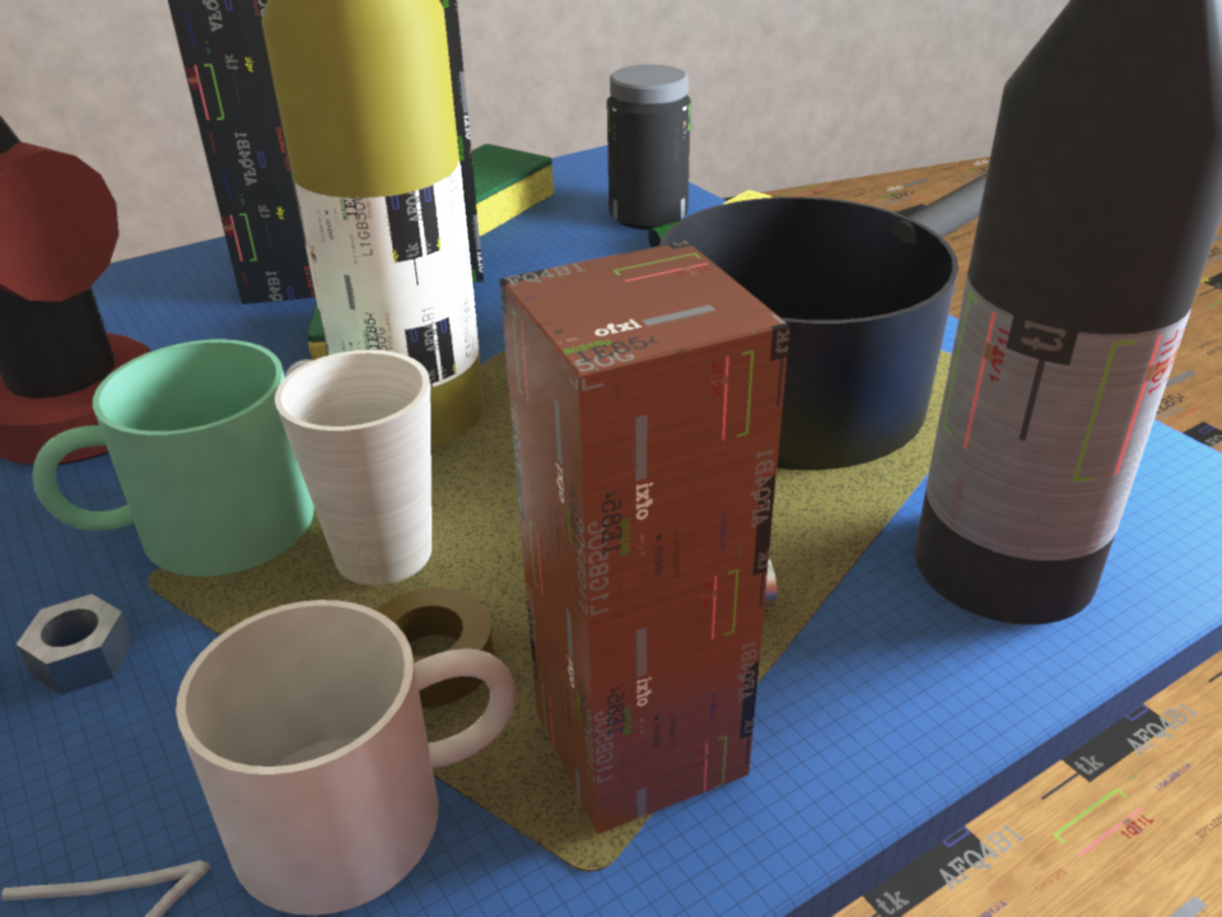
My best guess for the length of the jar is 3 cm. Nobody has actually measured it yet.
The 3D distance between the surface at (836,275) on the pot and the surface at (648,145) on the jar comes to 22 cm.
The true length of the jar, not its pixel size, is 13 cm.
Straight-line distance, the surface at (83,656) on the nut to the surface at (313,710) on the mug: 12 cm.
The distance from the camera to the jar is 83 cm.
